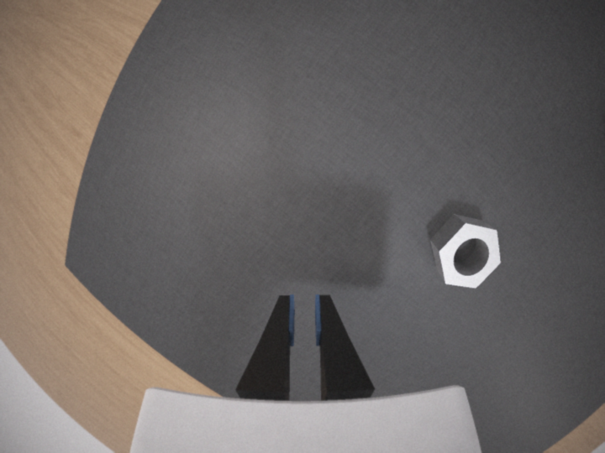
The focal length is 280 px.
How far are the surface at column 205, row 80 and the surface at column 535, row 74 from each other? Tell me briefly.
Just about 21.7 cm.
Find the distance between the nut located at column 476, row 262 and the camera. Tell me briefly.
It's 15.6 cm away.
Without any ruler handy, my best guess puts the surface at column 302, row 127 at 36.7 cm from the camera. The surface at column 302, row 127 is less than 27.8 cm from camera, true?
yes
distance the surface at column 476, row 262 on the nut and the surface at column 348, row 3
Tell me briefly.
Just about 17.8 cm.
